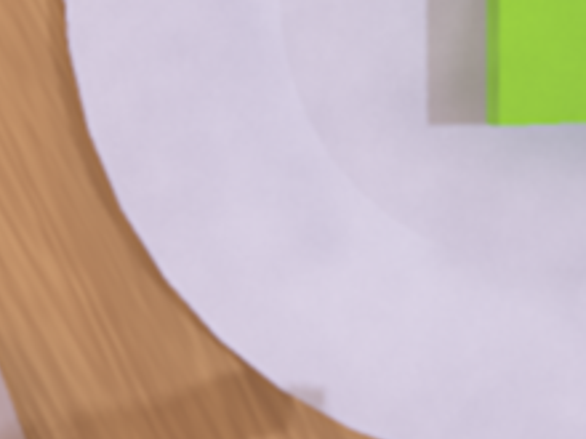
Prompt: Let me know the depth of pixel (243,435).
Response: 20.9cm

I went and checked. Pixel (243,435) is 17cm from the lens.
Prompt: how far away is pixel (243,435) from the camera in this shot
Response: 17cm

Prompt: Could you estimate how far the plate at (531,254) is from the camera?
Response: 15.5cm

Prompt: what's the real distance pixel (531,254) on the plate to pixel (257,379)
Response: 6.1cm

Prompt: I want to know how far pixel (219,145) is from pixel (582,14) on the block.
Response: 6.7cm

